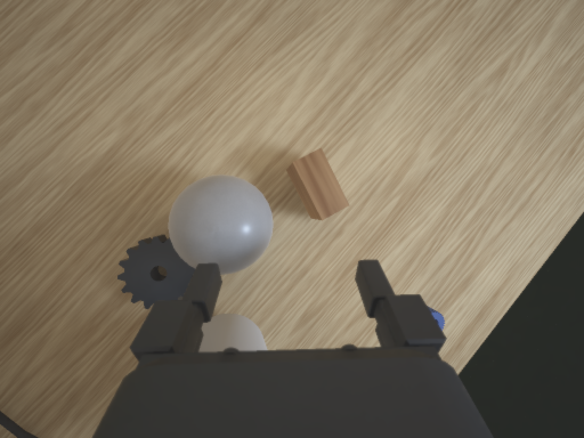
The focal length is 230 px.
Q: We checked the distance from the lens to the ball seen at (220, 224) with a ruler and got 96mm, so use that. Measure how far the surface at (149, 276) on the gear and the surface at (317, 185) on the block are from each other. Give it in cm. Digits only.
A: 10.8
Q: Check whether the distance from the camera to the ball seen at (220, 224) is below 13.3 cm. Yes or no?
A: yes
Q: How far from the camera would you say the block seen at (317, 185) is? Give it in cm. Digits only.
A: 12.8
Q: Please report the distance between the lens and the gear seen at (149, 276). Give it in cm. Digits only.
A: 13
